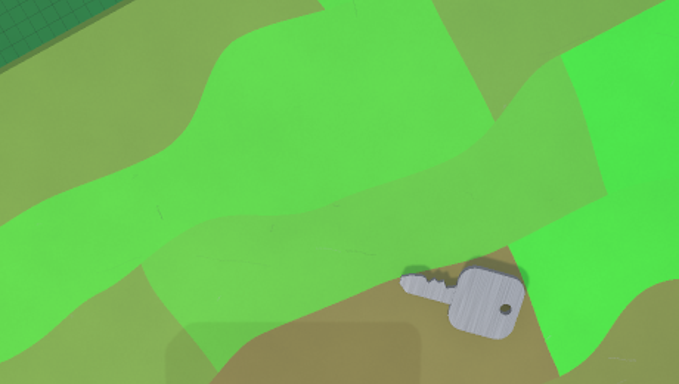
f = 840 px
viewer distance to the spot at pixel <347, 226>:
0.28 m
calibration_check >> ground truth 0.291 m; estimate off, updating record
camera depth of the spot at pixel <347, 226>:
0.291 m
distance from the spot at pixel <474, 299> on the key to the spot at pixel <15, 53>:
1.06 m
